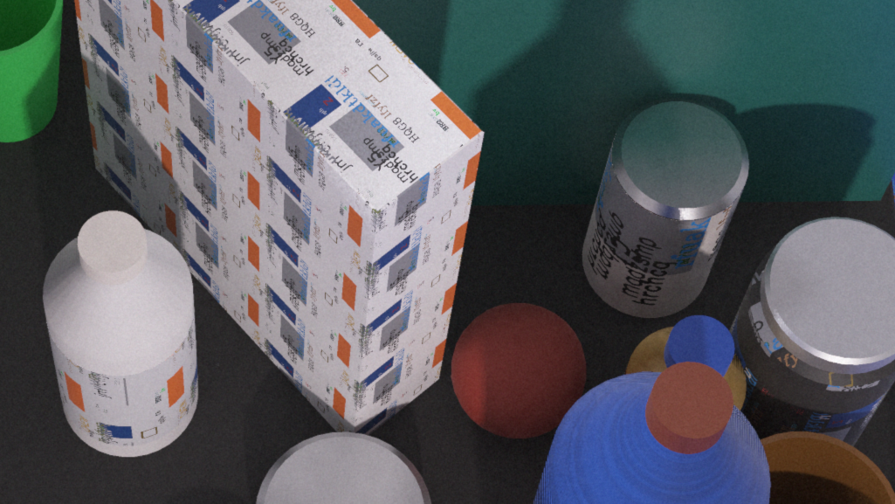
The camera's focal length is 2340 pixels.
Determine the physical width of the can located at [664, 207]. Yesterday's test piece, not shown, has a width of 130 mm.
64 mm.
